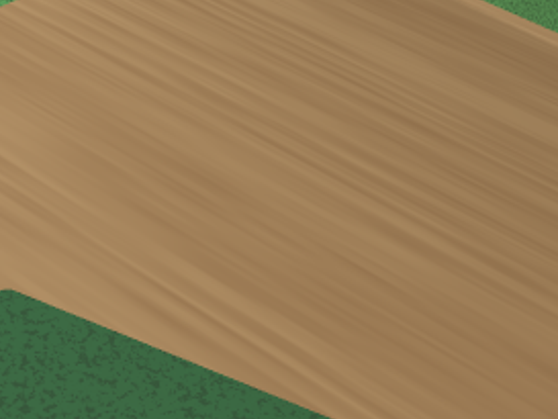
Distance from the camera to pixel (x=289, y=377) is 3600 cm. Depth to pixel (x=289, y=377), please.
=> It looks closer to 30.8 cm, so I'd double-check that 3600 cm.
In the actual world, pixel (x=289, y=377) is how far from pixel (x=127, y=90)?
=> roughly 14.6 cm
